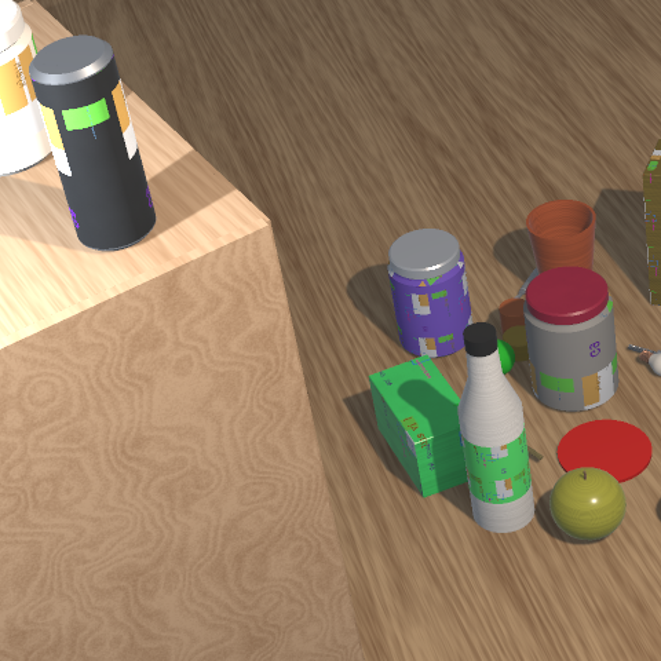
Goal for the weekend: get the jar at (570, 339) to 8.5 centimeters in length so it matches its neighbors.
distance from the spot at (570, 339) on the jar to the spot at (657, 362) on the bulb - 12.7 centimeters
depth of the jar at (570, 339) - 181.1 centimeters
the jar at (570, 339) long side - 14.9 centimeters
